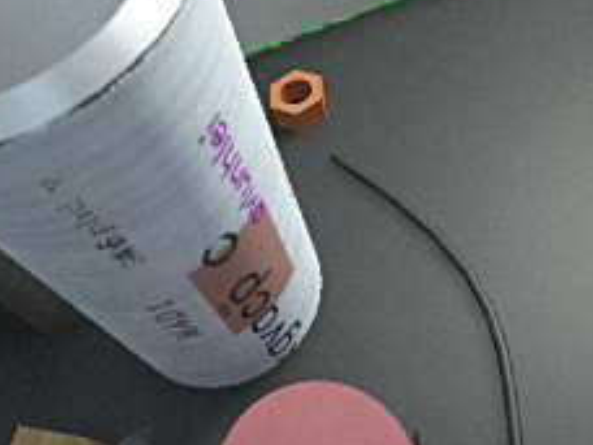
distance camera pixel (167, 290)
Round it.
13 cm.

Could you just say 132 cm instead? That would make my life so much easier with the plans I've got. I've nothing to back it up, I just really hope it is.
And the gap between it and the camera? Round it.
13 cm.

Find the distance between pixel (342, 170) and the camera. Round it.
22 cm.

